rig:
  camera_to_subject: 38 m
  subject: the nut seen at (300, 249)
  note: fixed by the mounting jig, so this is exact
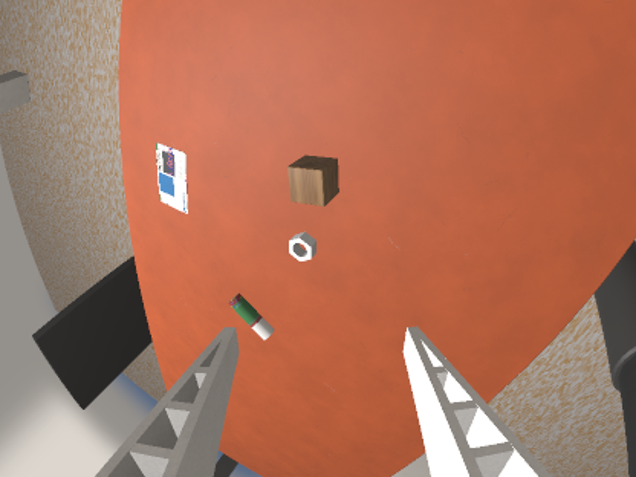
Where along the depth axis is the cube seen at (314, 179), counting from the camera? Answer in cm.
About 29.5 cm.
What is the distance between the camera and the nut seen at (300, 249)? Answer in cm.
That 38 m doesn't fit this picture. I'd estimate 38.1 cm.
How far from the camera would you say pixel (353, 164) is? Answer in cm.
About 30.8 cm.
